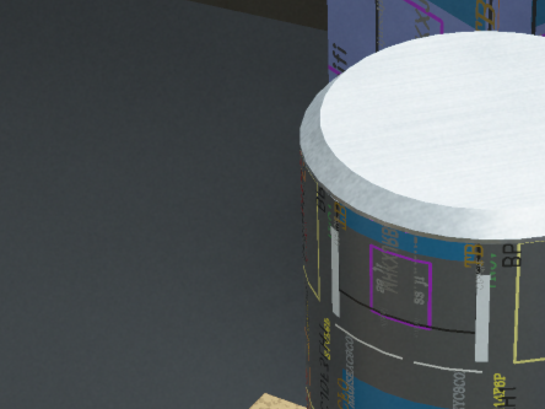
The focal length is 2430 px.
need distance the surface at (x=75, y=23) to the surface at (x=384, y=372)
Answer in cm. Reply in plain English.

roughly 58cm

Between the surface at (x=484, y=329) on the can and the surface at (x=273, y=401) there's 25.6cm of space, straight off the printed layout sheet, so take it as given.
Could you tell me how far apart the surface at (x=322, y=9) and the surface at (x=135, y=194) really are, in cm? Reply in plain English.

43.9cm

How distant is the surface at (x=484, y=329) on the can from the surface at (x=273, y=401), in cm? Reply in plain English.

It comes to 25.6cm.

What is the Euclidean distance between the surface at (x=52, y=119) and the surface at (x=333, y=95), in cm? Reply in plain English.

I get 48.9cm.

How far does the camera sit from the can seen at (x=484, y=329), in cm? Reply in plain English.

45.2cm.

